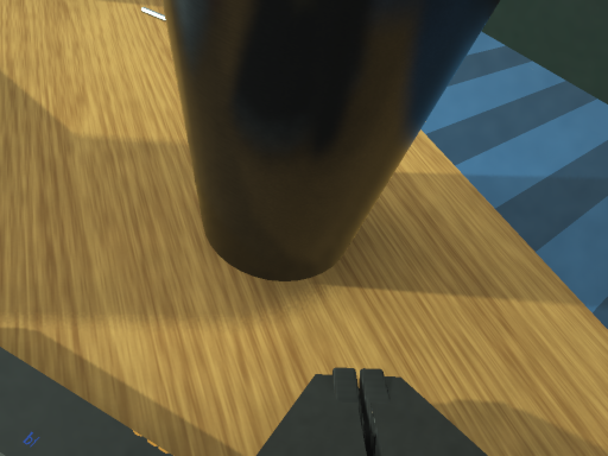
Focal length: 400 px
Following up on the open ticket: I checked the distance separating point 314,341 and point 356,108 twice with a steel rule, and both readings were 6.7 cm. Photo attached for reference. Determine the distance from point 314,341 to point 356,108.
6.7 cm

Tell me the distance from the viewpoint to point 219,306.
11.2 cm

